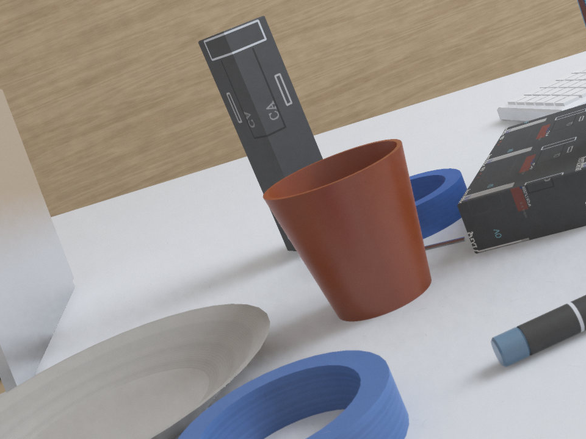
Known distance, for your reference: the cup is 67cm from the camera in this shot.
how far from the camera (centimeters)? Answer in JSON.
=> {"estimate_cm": 67}
